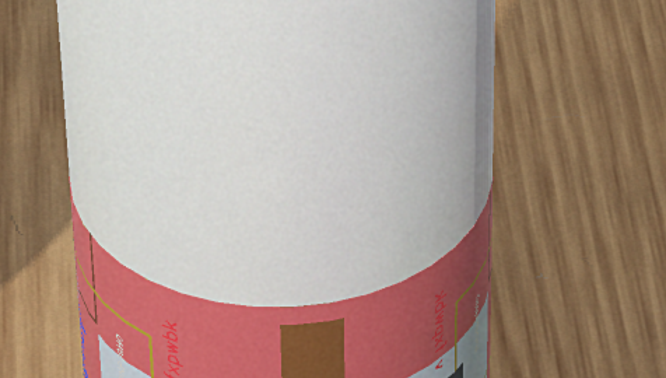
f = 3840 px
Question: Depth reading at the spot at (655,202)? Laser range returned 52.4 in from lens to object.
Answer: It's 52.4 in away.

